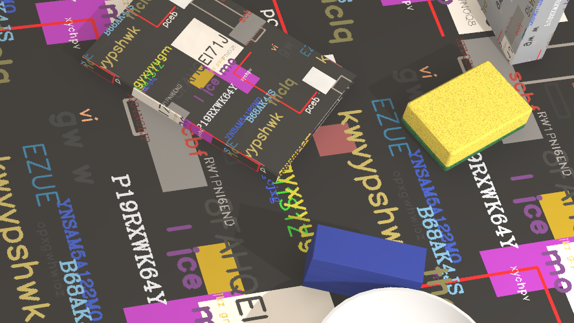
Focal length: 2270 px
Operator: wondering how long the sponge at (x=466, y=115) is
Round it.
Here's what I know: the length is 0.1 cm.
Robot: 0.1 cm can't be right. It looks like about 0.1 m.
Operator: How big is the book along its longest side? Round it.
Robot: approx. 0.2 m
